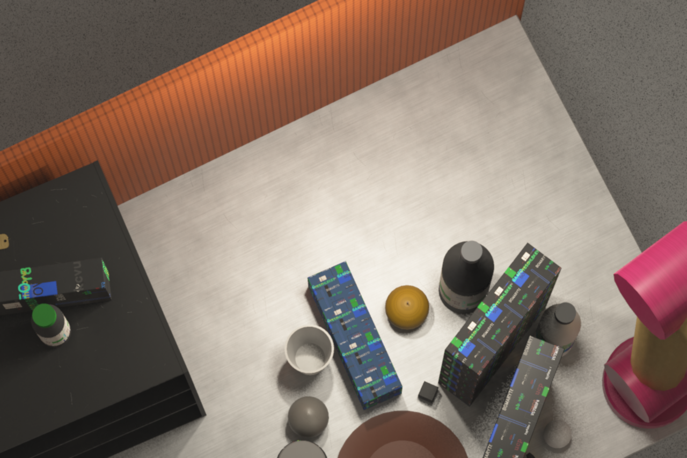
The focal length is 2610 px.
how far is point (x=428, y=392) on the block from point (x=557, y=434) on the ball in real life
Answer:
0.2 metres
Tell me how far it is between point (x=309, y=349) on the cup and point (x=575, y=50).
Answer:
1.07 metres
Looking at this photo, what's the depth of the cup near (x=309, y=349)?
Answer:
3.98 metres
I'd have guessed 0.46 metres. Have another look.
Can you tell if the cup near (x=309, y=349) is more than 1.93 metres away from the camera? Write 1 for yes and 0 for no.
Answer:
1
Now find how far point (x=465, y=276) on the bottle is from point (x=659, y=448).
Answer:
1 metre
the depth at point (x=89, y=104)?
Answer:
4.77 metres
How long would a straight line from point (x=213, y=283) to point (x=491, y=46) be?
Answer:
0.57 metres
